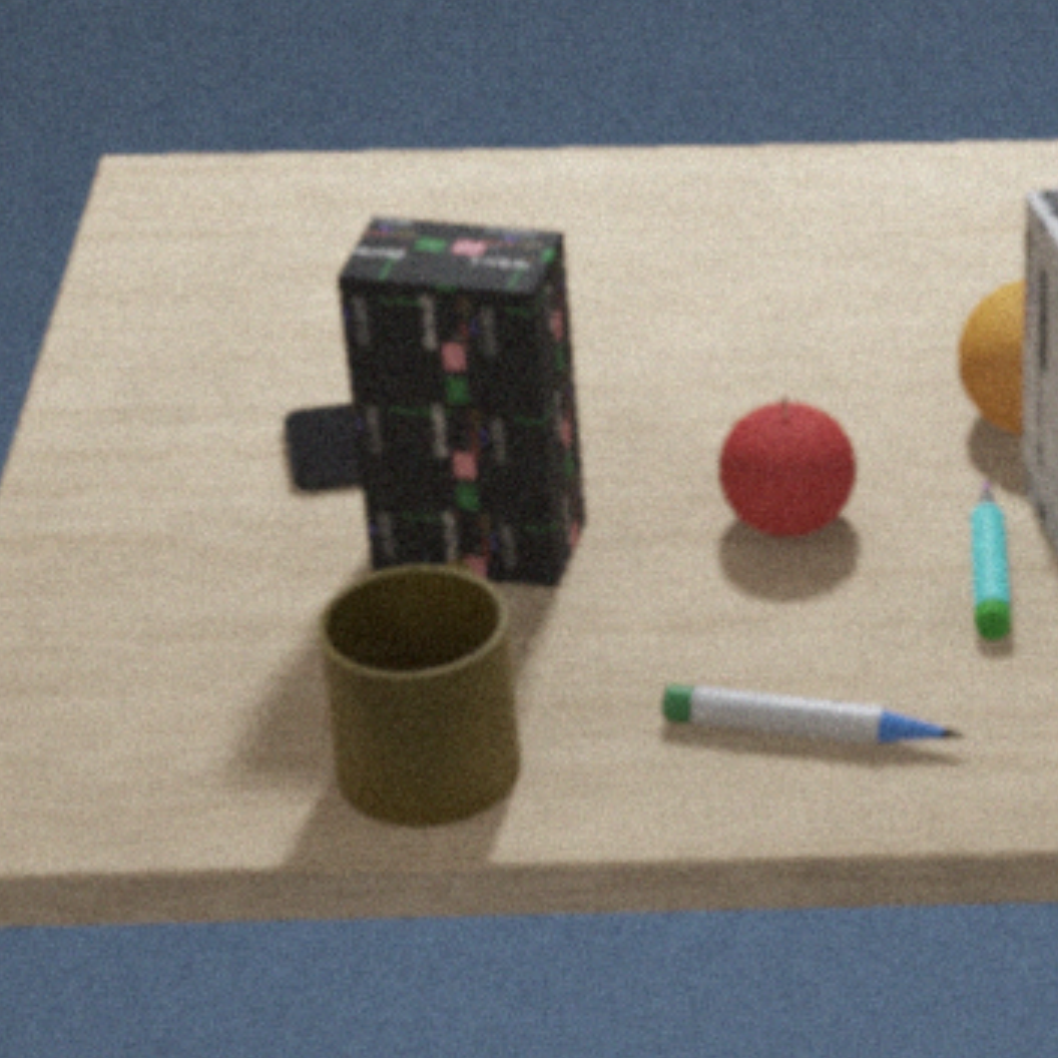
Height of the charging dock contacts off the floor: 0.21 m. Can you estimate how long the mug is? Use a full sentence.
The longest visible dimension of the mug is 0.12 m.
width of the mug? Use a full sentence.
Width-wise, the mug comes in at 0.08 m.
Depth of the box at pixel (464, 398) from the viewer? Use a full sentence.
The range from the camera to the box at pixel (464, 398) is 1.77 m.
